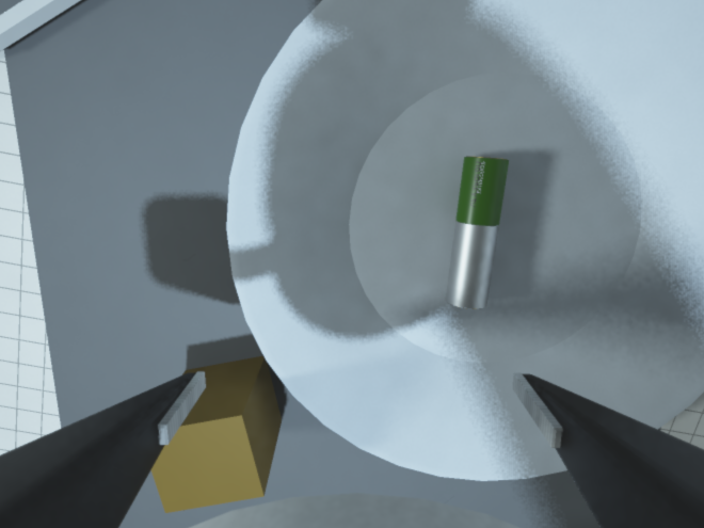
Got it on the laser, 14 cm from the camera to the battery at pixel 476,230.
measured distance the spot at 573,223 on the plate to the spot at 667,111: 4 cm
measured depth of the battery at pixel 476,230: 14 cm
